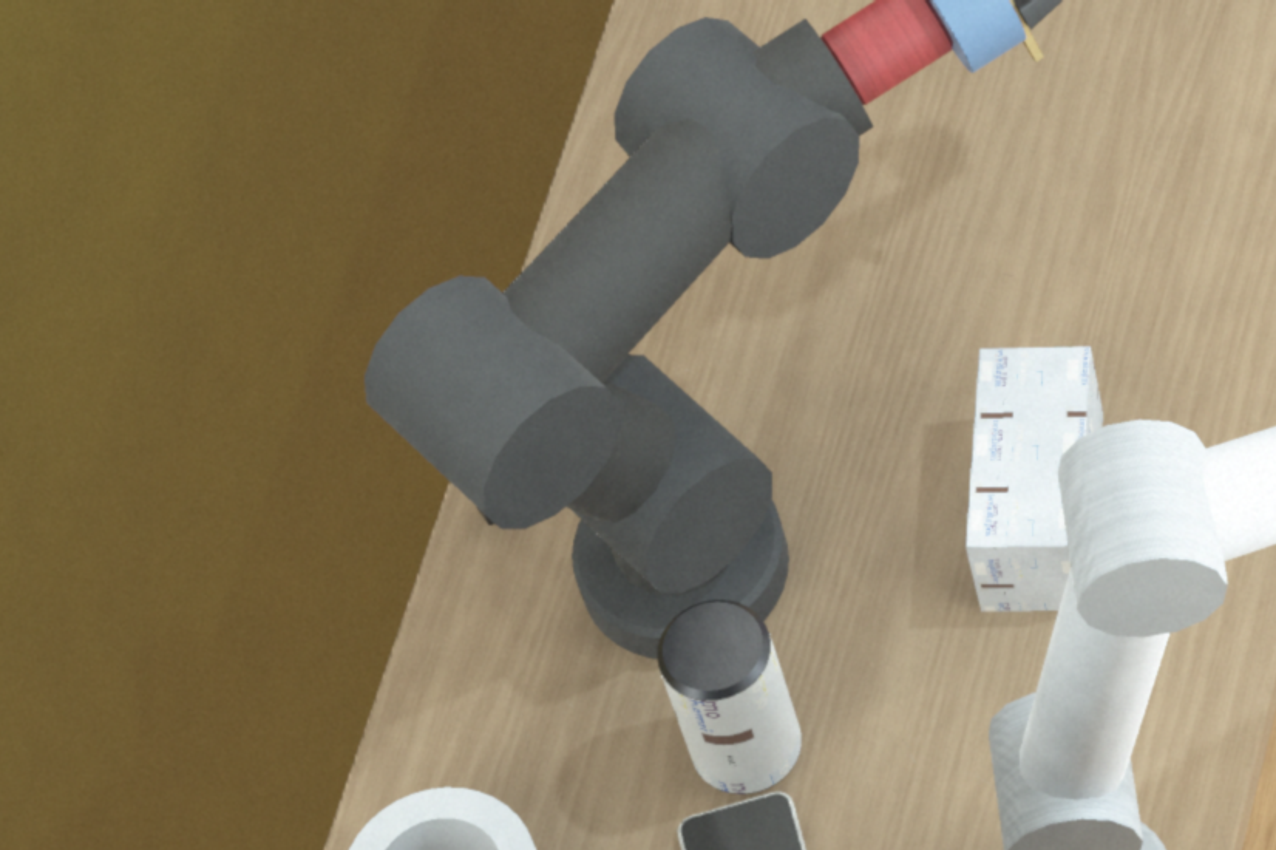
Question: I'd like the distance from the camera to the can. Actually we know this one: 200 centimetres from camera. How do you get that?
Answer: Depth ~ 200.0 cm (your figure)
No estimate is needed, so the answer is 200.0 cm.
